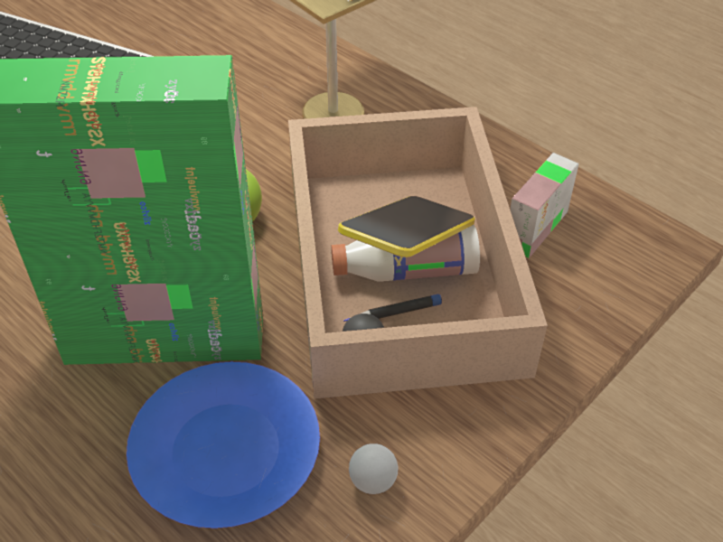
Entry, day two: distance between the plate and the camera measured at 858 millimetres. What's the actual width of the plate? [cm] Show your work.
Distance = 85.8 cm, as given
Edge pixels: (131, 475), (315, 414)
Apparent span = sqrt((315 - 131)^2 + (475 - 414)^2) = 194 px
Focal length: about 920 px
Actual span = distance * apparent span / focal length = 85.8 * 194 / 920 = 18.1 cm
